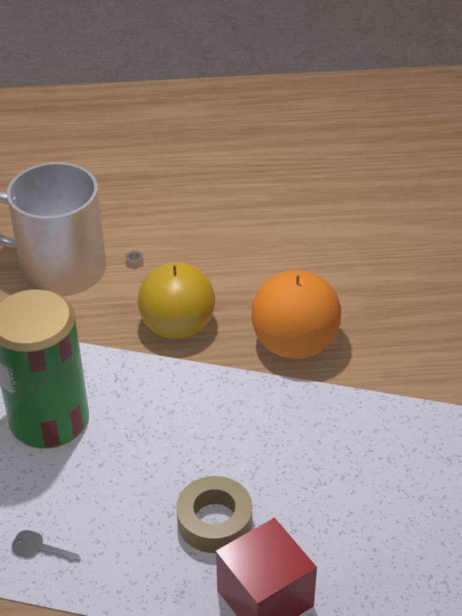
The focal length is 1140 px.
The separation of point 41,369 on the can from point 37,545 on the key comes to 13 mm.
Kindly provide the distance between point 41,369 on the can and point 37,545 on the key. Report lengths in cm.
It looks closer to 13.2 centimetres, so I'd double-check that 13 mm.
